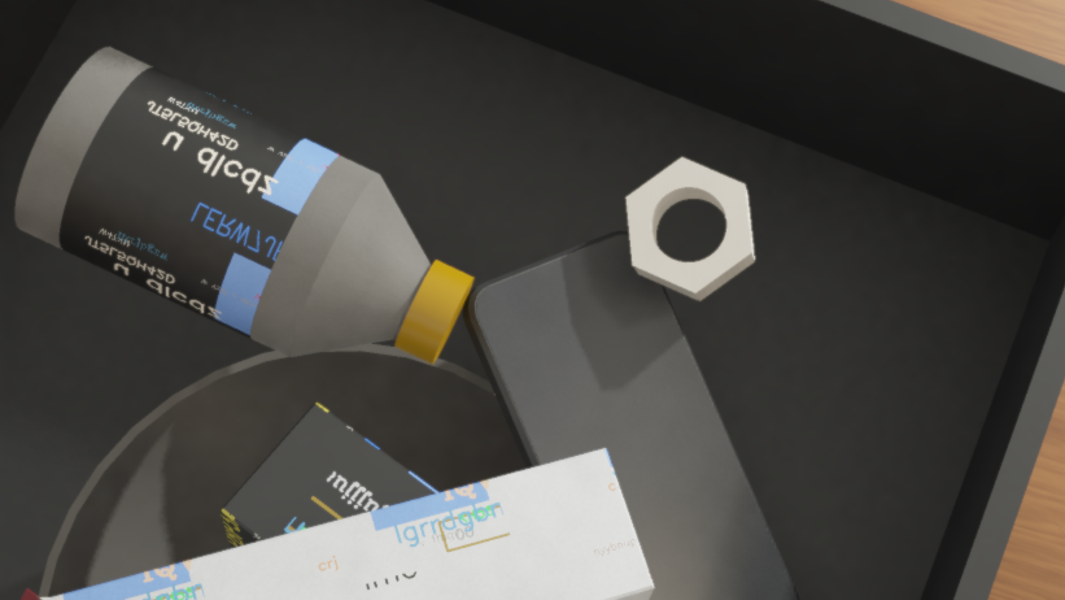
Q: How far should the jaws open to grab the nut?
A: roughly 3.9 cm
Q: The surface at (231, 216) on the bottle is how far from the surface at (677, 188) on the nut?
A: Estimated: 14.3 cm.
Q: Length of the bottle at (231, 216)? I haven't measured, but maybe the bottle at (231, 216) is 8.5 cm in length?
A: My estimate is 13.5 cm.
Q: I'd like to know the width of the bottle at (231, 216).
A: The bottle at (231, 216): about 6.2 cm.
